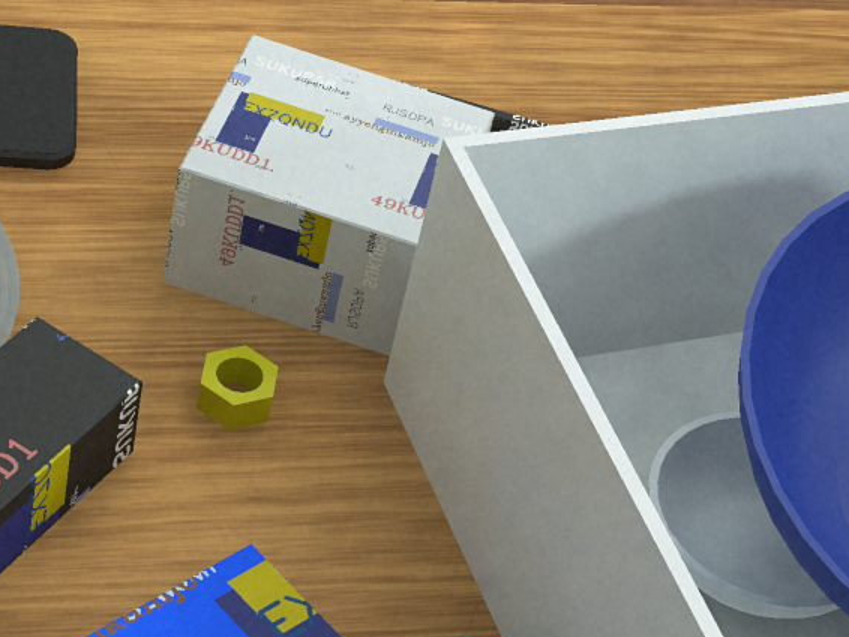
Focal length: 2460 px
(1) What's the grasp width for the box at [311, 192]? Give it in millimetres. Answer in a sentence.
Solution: Edge to edge, the box at [311, 192] spans 87 mm.
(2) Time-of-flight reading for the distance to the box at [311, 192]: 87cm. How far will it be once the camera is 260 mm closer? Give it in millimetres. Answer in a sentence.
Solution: That would be 610 mm.
